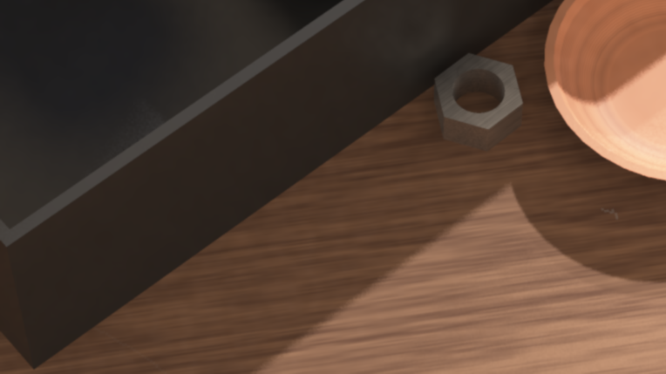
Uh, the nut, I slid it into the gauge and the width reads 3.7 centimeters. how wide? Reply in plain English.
3.7 centimeters

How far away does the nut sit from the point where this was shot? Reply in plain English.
It's 126.9 centimeters away.

